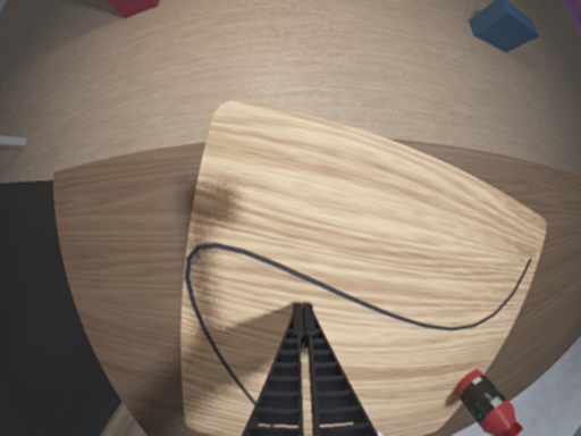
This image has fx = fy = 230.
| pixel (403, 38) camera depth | 724 mm |
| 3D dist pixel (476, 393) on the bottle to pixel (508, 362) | 137 mm |
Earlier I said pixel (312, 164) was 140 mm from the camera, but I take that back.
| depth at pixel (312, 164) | 154 mm |
